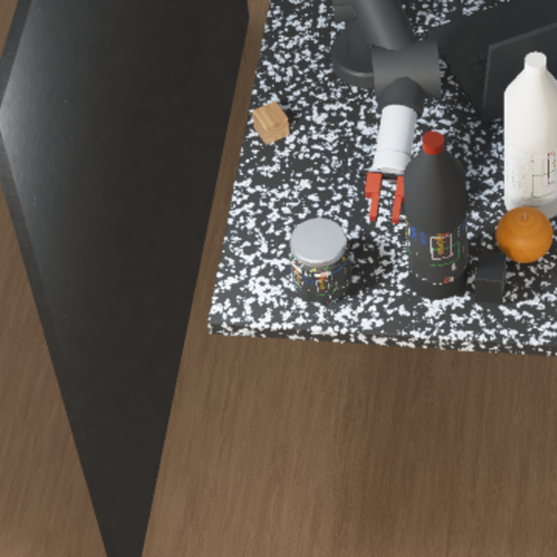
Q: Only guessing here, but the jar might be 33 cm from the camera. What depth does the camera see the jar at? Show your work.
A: Real size ≈ 12.6 cm
Endpoints: (315, 218), (325, 303)
Size in the image = √((325 - 315)² + (303 - 218)²) = 86 px
Focal length ≈ 2120 px
Distance from the camera = focal length × real size / size in the image = 2120 × 12.6 / 86 = 310.6 cm
